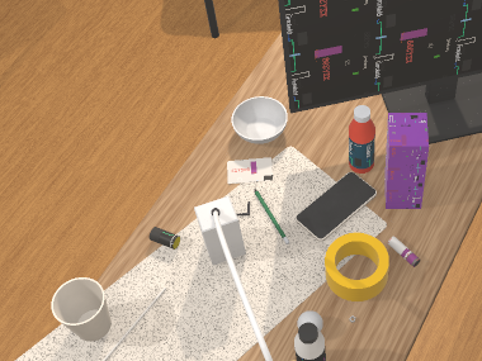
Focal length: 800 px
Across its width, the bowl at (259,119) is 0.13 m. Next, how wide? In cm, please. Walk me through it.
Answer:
True size = 13.0 cm (as stated)
Answer: 13.0 cm
